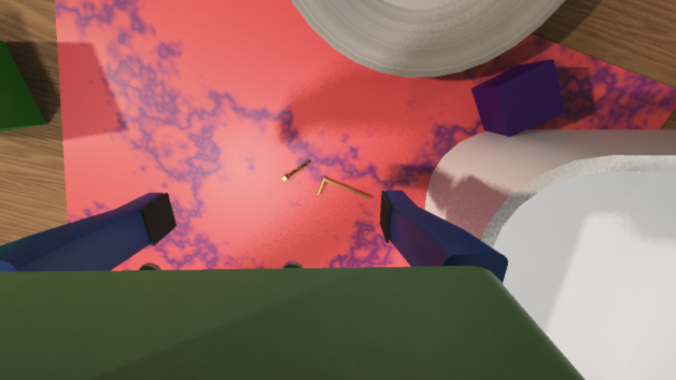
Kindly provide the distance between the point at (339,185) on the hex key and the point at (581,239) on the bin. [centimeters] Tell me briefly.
Looks like 20.8cm.
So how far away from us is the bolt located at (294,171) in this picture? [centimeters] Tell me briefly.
Estimated at 20.5cm.
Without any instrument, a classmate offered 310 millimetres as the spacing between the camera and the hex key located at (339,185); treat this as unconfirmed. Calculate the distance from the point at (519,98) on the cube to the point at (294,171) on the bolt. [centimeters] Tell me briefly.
roughly 15.6cm
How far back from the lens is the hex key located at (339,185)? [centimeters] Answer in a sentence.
It's 20.9cm away.
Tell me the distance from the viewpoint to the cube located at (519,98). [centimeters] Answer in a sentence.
It's about 15.4cm away.
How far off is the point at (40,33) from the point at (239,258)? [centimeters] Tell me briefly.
Around 21.9cm.
